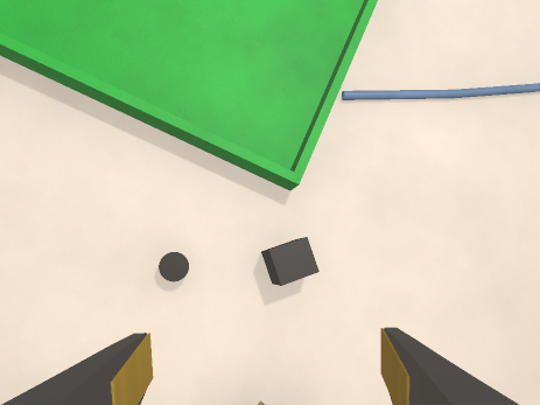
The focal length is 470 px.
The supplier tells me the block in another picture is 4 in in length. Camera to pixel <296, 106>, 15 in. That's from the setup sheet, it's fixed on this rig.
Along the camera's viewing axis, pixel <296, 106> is 15 in out.
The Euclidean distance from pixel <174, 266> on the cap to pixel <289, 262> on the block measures 3 in.
